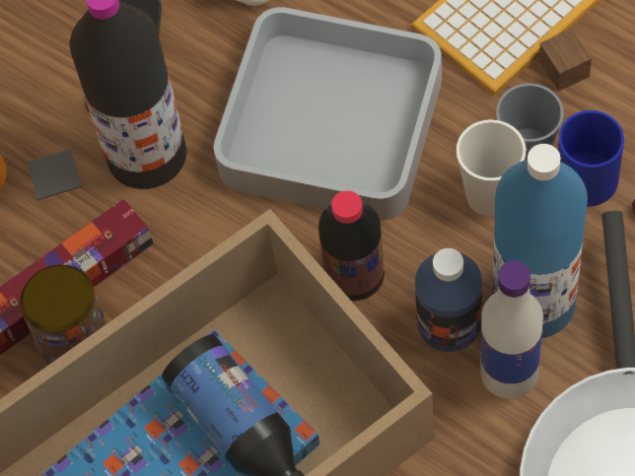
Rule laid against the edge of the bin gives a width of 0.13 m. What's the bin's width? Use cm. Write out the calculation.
True span ≈ 13.0 cm, as given
There's nothing to calculate: the width is 13.0 cm.
